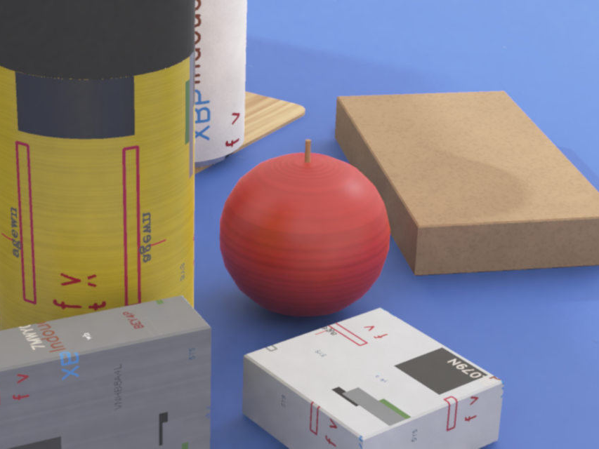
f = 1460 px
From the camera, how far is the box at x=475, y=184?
28.9 in
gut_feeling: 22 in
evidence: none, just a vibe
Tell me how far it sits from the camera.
28.9 in
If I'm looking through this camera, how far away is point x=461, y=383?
21.9 in
